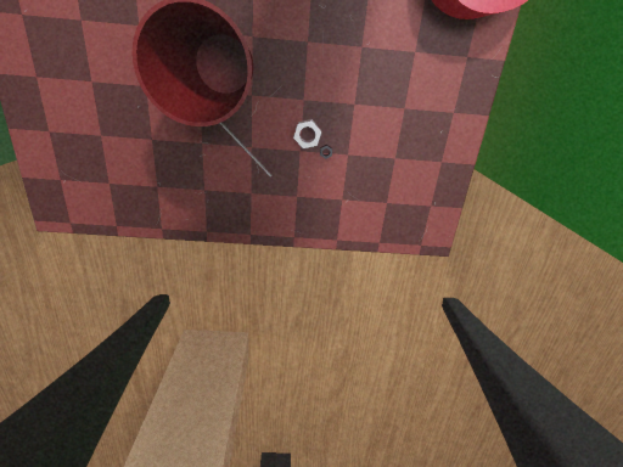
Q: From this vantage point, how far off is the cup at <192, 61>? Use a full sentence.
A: The camera depth at the cup at <192, 61> is 13.3 inches.
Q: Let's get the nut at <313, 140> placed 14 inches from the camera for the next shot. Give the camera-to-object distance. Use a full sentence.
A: The nut at <313, 140> is at a depth of 14.7 inches.
